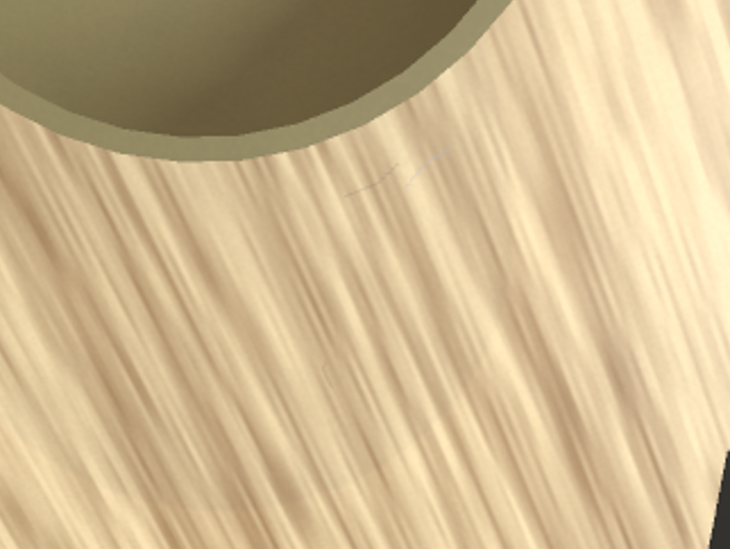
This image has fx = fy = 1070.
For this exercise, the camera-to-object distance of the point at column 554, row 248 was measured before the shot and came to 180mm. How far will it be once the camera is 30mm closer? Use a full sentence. Going by the figure you gave, it's 150mm.
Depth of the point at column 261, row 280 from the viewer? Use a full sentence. The camera is separated from the point at column 261, row 280 by 178mm.
